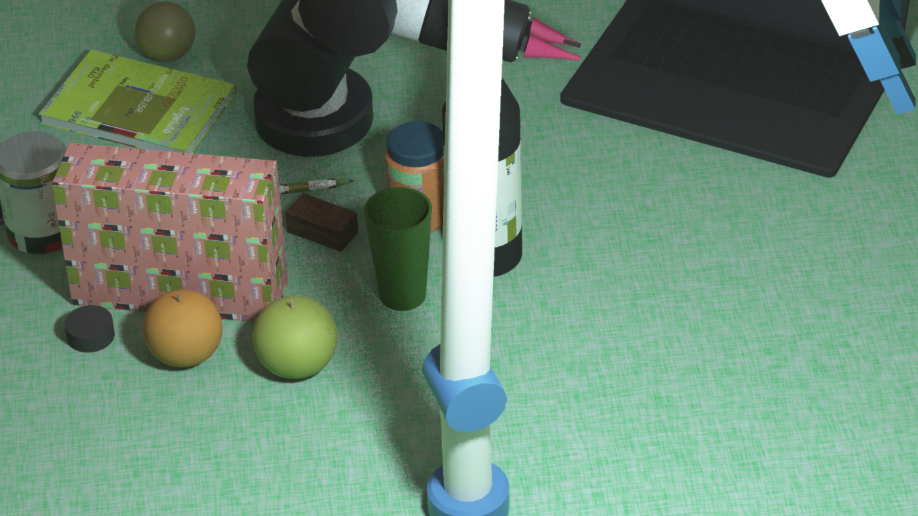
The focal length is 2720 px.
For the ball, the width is 7 cm.
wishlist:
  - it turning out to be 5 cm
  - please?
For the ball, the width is 7 cm.
